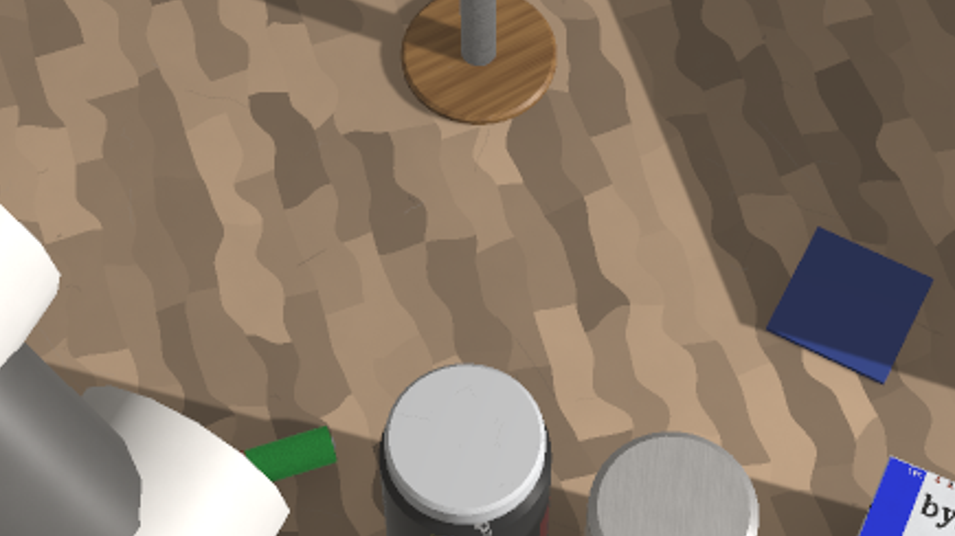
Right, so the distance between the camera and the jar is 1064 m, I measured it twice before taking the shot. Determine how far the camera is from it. I think there's been a mix-up: it looks like 1064 mm, not 1064 m.
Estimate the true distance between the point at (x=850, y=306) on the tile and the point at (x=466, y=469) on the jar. 271 mm.
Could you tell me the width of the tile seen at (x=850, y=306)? 61 mm.
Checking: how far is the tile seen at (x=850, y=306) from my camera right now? 1253 mm.
